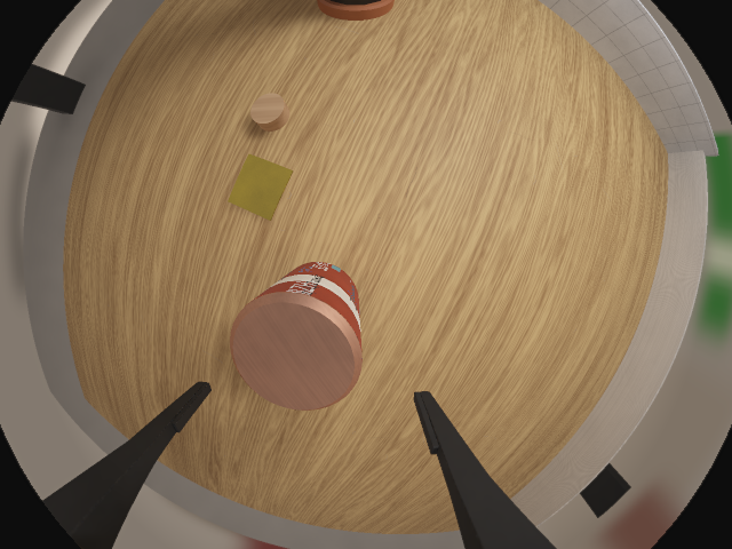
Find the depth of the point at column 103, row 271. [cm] 20.4 cm
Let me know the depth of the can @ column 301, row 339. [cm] 11.4 cm
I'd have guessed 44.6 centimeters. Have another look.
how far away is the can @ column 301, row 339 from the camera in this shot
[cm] 11.4 cm
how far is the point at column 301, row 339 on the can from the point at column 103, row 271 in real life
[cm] 35.3 cm
